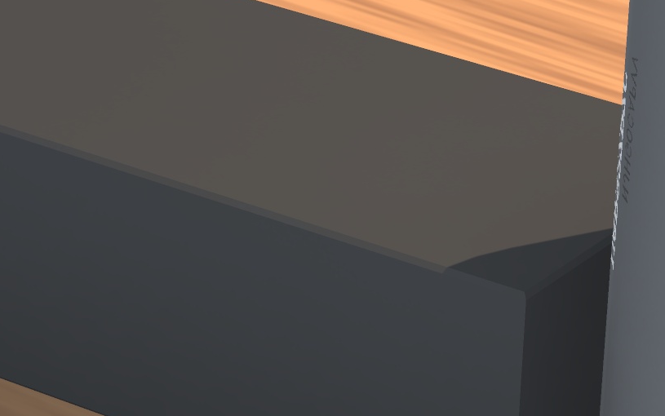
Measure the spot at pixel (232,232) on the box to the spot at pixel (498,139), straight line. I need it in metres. 0.048 m.
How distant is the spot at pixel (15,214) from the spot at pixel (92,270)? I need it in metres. 0.016 m.
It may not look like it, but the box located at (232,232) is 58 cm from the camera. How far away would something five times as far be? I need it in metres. 2.9 m.
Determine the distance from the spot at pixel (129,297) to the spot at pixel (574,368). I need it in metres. 0.072 m.
